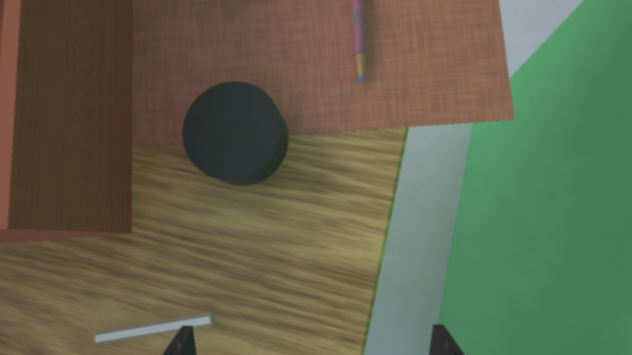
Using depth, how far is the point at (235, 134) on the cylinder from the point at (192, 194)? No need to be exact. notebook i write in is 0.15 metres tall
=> about 0.05 metres
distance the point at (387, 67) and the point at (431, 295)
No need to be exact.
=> about 0.91 metres
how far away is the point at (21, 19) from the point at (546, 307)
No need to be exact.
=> about 0.57 metres
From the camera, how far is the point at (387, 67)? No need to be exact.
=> about 0.22 metres
